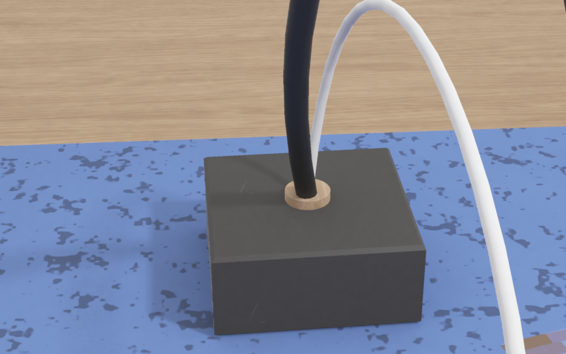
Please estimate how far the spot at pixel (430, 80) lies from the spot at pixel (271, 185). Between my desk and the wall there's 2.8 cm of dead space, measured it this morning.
235.8 cm

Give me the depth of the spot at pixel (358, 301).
55.5 cm

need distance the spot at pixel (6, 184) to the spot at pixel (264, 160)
17.7 cm

